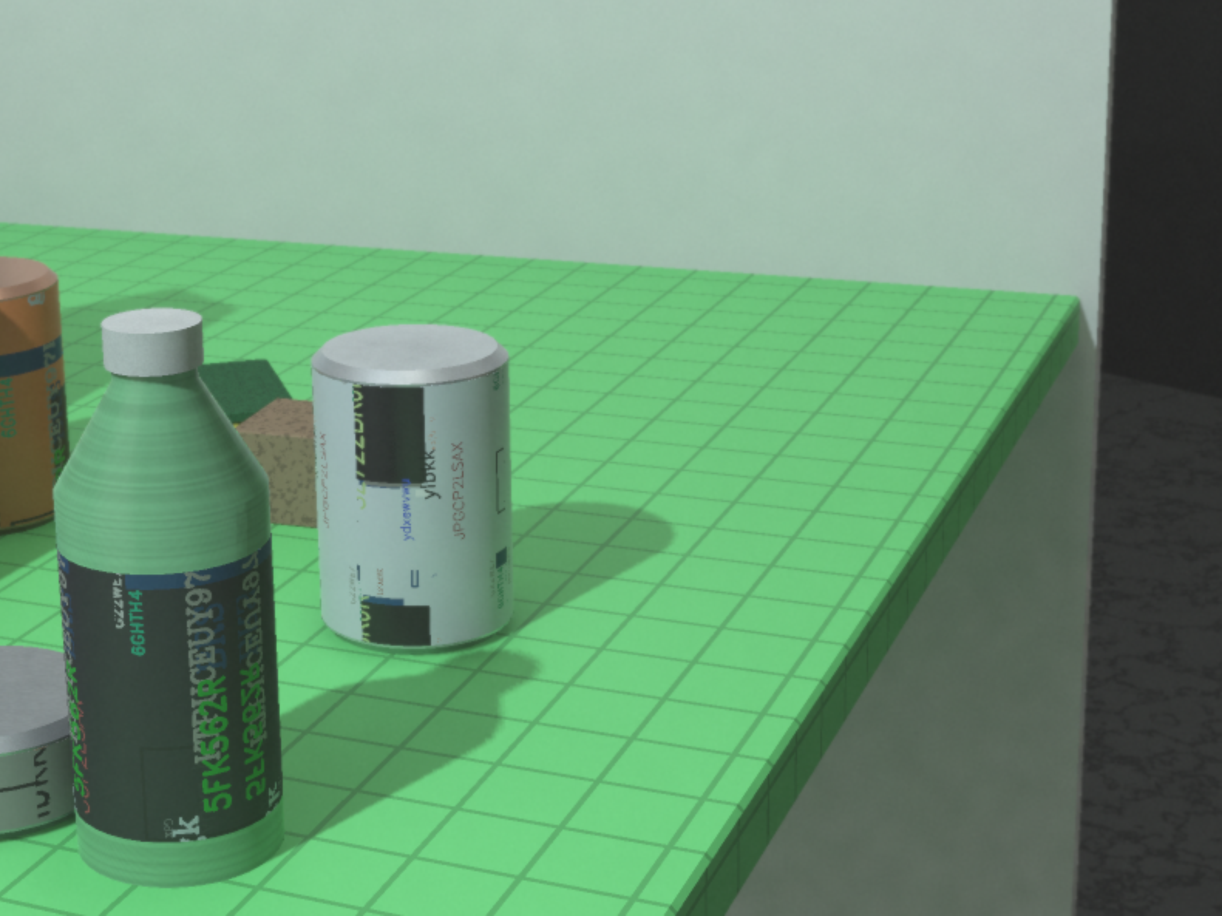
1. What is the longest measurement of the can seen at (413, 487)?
Roughly 12.3 centimeters.
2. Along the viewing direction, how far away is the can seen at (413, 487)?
Roughly 86.1 centimeters.
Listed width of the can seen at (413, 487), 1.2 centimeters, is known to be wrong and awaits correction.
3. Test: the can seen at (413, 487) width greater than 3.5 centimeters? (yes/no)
Yes.
